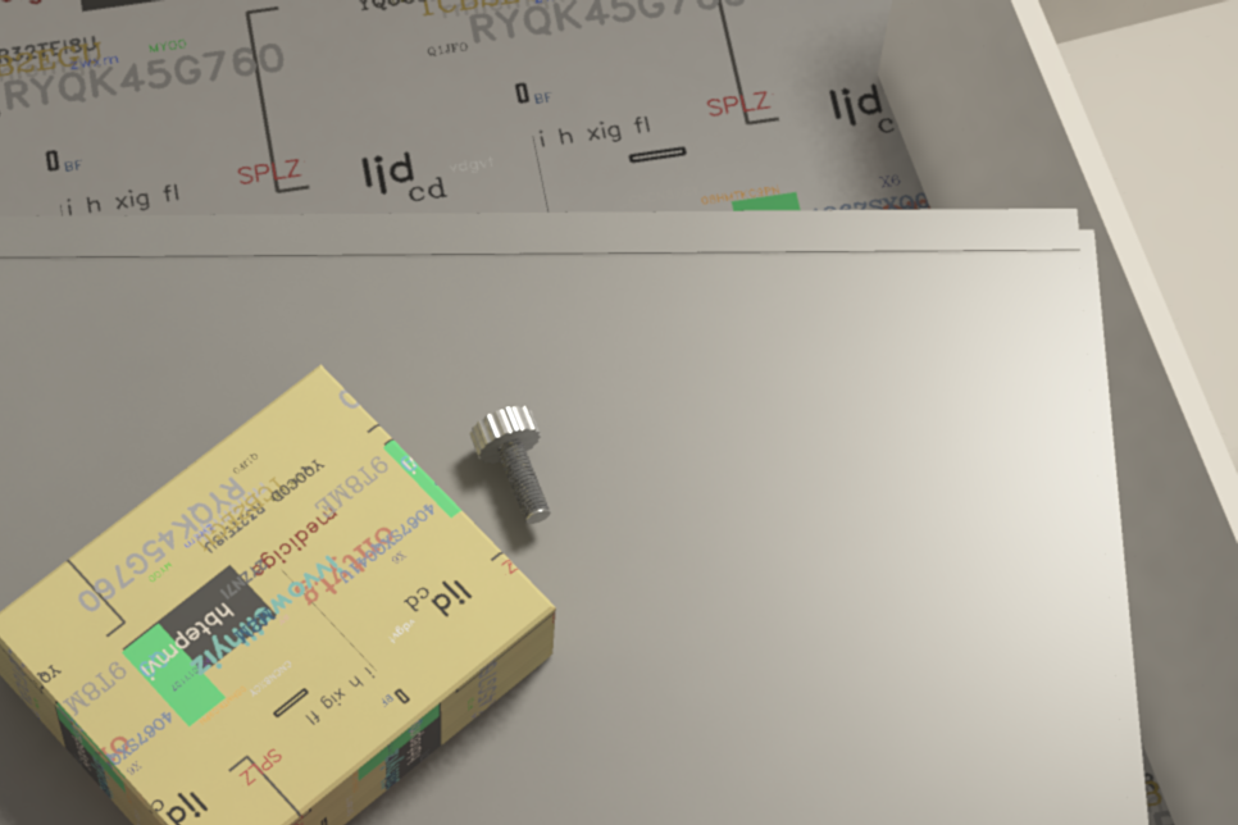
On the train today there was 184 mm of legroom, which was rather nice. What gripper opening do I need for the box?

94 mm

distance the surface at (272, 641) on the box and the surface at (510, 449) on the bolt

74 mm

